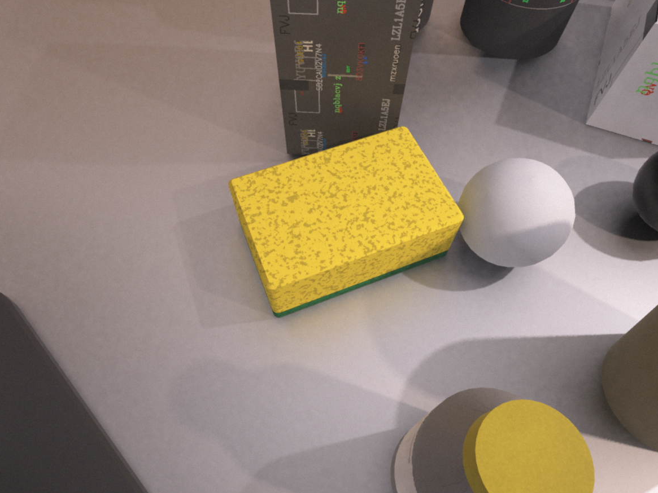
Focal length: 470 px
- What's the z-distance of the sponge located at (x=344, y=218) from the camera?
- Depth: 228 millimetres.
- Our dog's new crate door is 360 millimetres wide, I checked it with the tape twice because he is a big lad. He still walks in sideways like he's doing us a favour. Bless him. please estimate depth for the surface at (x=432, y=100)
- Around 322 millimetres.
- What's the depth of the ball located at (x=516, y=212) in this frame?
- The camera is 217 millimetres from the ball located at (x=516, y=212).
